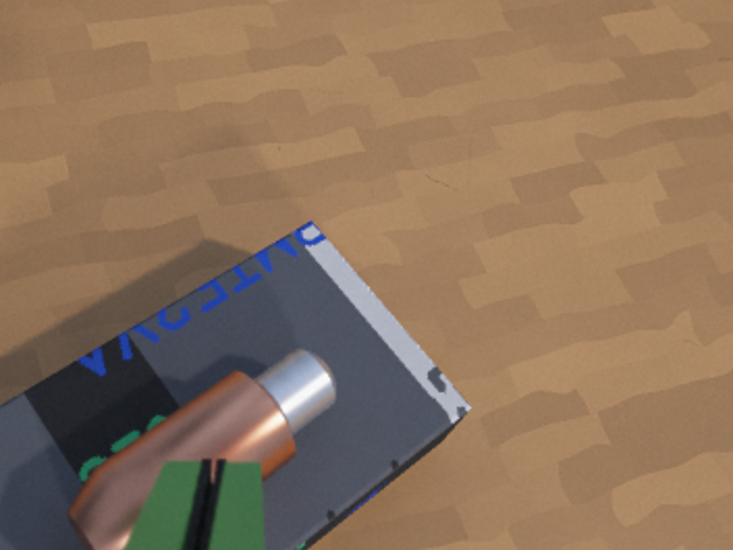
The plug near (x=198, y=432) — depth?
14.9 centimeters.
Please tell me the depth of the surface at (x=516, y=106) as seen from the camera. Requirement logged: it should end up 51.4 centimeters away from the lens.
25.5 centimeters.
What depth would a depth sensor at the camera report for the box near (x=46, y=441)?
16.1 centimeters.
